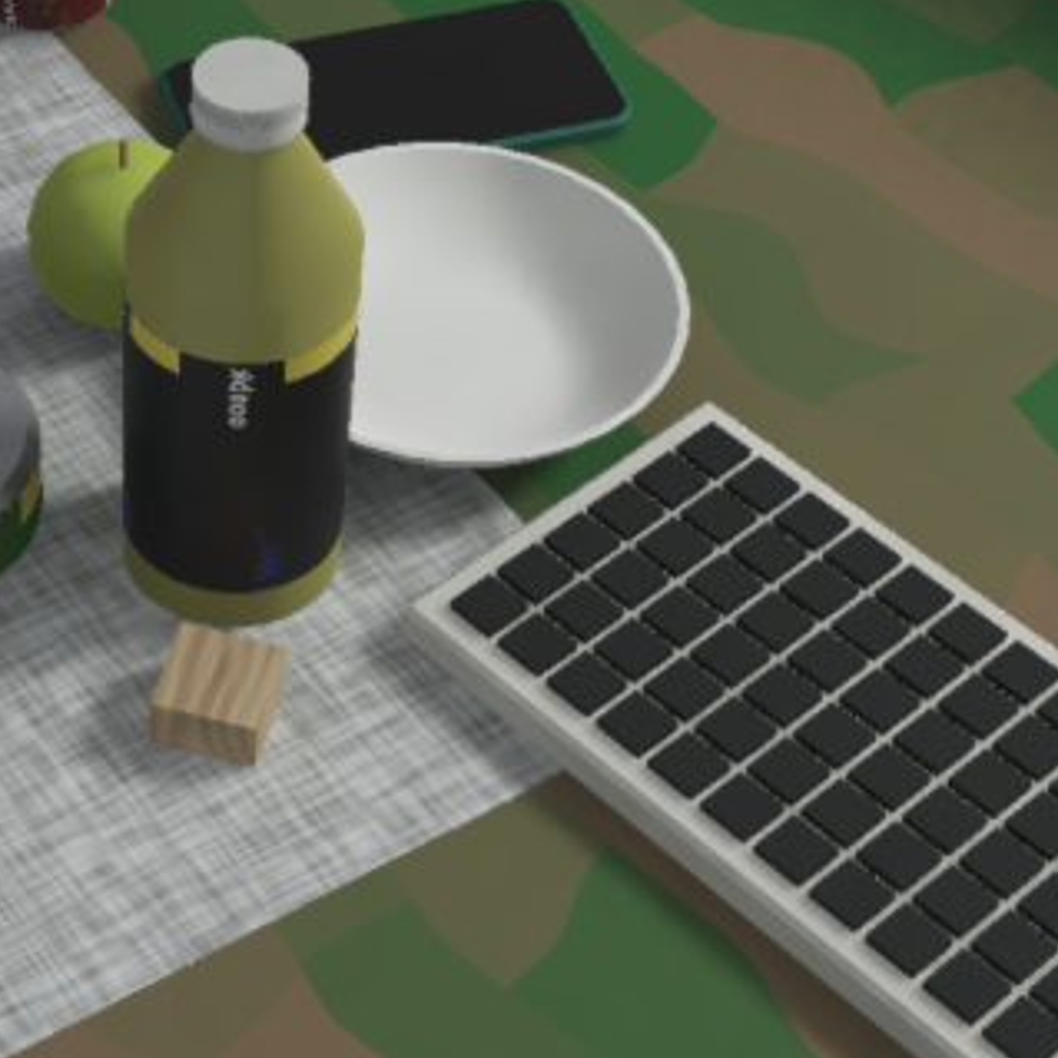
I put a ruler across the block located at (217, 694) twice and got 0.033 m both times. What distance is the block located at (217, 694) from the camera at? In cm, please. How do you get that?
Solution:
Actual span = 3.3 cm (as stated)
Opposite edges: (159, 680), (275, 709)
Apparent span = √((275 - 159)² + (709 - 680)²) = 120 px
Focal length ≈ 3160 px
Depth = focal length × actual span / apparent span = 3160 × 3.3 / 120 = 86.9 cm
